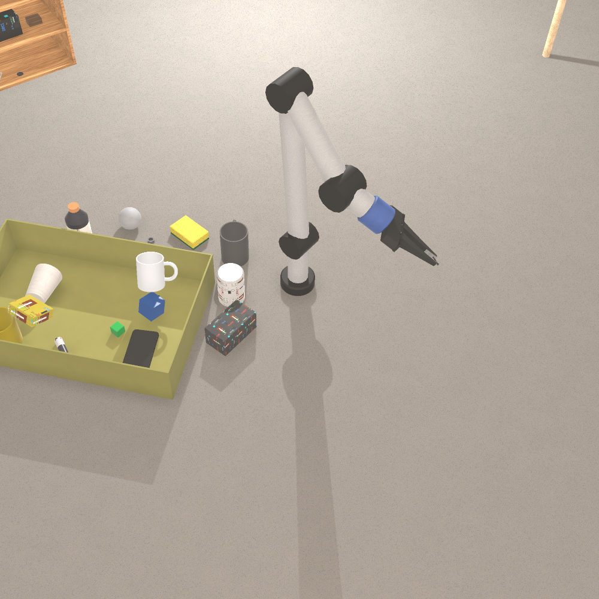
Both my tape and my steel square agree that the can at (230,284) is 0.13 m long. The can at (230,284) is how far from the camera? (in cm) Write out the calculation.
Actual span ≈ 13.0 cm, as given
Edges: (229, 263), (232, 301)
Span in the image = √((232 - 229)² + (301 - 263)²) = 38 px
Focal length ≈ 820 px
Depth = focal length × actual span / span in the image = 820 × 13.0 / 38 = 280.5 cm
